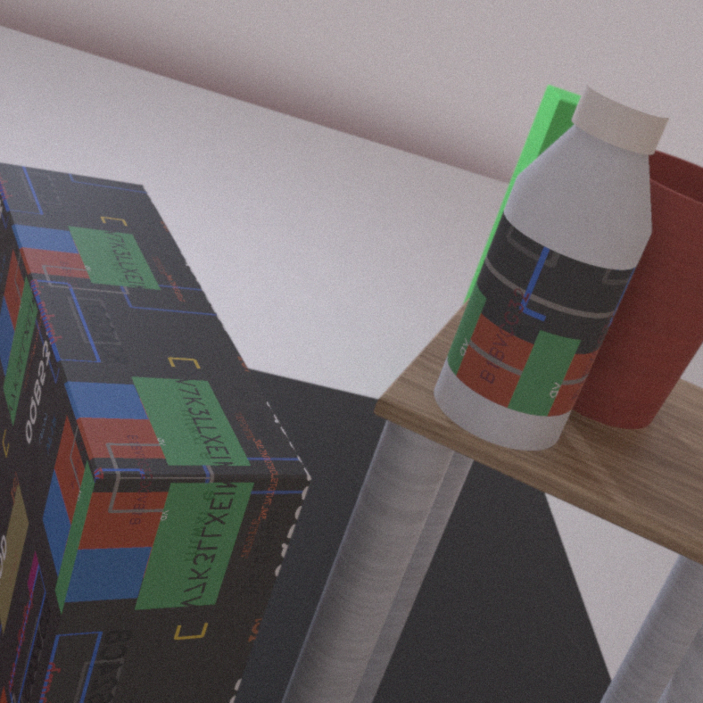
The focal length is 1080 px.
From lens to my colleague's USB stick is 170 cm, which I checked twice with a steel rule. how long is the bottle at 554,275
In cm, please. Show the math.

Distance from the camera ~ 36.8 cm
Endpoints: (489, 440), (628, 93)
Apparent span = sqrt((628 - 489)**2 + (440 - 93)**2) = 374 px
Physical span = distance from the camera * apparent span / focal length = 36.8 * 374 / 1080 = 12.7 cm
